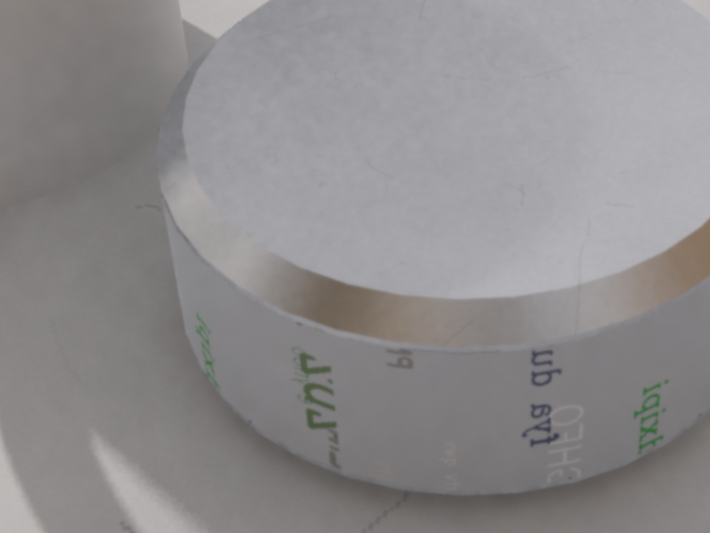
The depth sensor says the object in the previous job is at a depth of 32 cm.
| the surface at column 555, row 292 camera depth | 20.5 cm |
